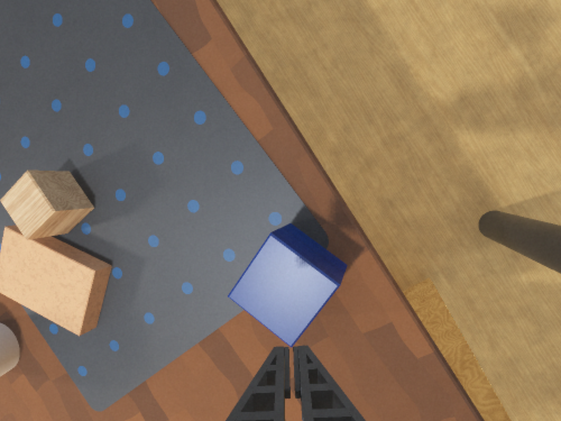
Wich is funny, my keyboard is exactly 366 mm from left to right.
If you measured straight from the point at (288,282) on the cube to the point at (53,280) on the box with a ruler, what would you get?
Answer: 240 mm
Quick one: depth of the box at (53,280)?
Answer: 318 mm
